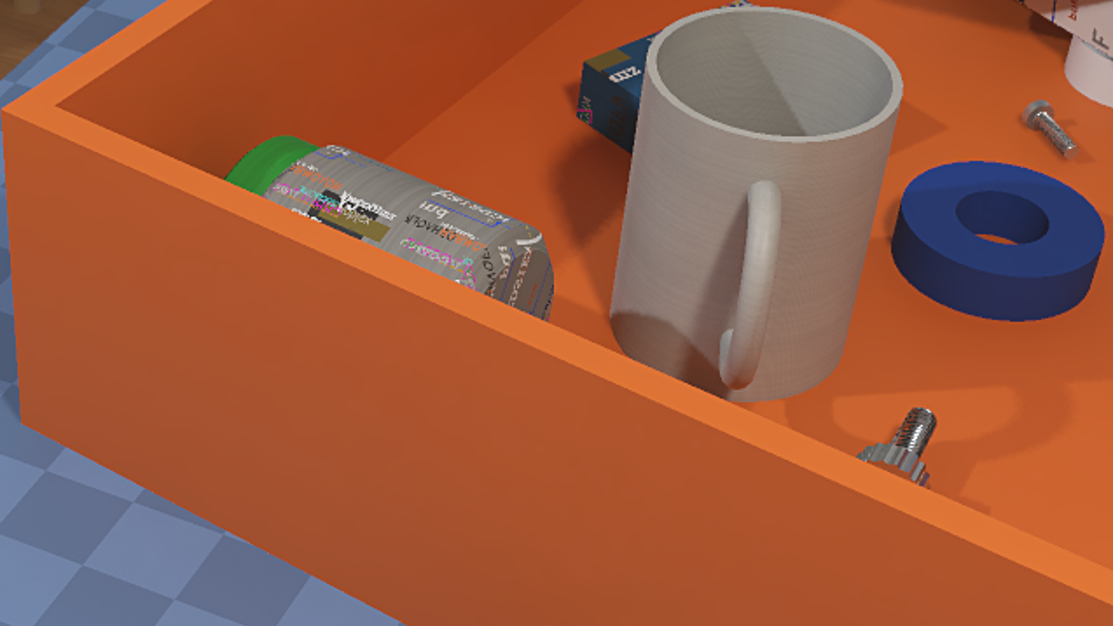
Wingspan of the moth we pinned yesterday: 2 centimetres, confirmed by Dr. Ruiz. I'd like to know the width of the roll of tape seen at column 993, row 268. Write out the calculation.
Distance: about 79.6 cm
Edges: (899, 216), (1095, 265)
Size in the image = sqrt((1095 - 899)^2 + (265 - 216)^2) = 202 px
Focal length: about 2310 px
True size = distance * size in the image / focal length = 79.6 * 202 / 2310 = 7.0 cm
